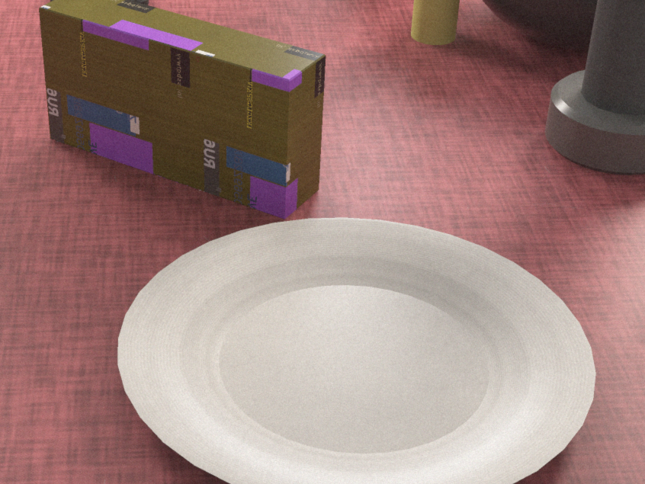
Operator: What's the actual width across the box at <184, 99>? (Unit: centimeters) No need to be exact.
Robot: The box at <184, 99>: about 10 centimeters.
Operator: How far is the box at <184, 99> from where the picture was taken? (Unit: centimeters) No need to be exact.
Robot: The box at <184, 99> sits about 77 centimeters away.
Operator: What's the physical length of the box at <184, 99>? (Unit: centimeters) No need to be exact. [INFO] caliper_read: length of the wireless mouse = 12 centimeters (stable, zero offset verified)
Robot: It's 18 centimeters long.
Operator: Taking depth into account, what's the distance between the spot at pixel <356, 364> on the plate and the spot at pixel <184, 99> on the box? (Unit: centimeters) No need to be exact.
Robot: Estimated: 21 centimeters.
